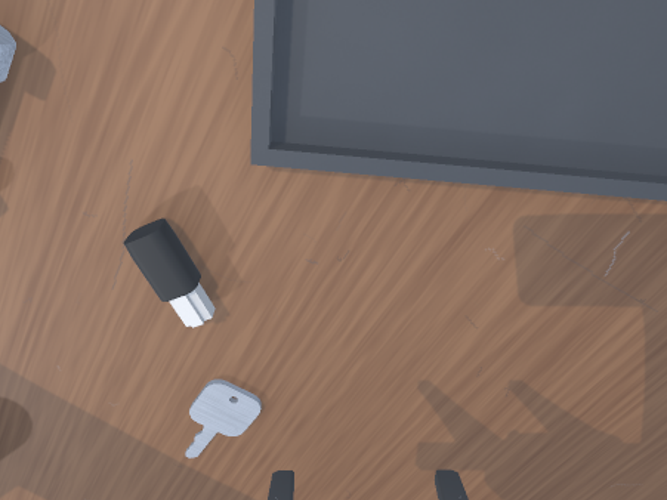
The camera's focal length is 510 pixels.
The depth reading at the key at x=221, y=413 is 9 inches.
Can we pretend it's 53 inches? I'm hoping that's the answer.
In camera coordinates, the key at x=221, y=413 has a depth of 9 inches.
